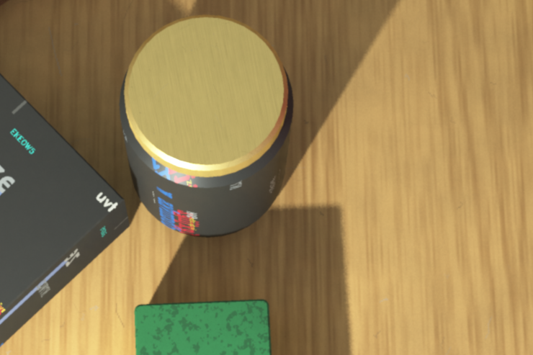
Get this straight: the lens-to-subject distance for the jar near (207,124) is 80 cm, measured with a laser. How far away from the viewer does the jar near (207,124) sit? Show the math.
Depth = 80.0 cm (given)
No estimate is needed, so the answer is 80.0 cm.
